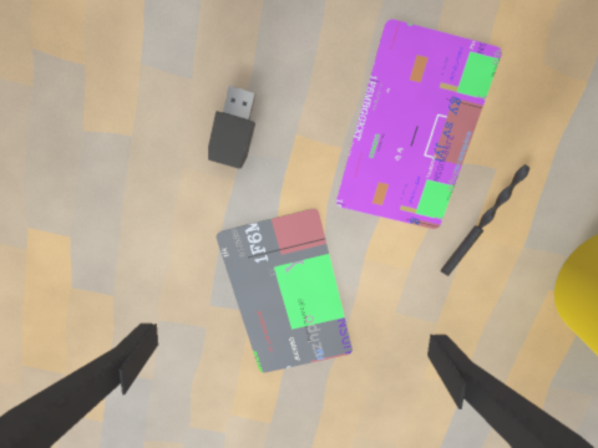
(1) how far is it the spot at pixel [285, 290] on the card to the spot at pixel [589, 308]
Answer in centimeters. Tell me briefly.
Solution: Looks like 14 centimeters.
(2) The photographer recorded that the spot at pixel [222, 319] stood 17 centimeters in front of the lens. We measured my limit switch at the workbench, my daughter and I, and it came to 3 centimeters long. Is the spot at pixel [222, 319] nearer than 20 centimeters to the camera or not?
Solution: Yep
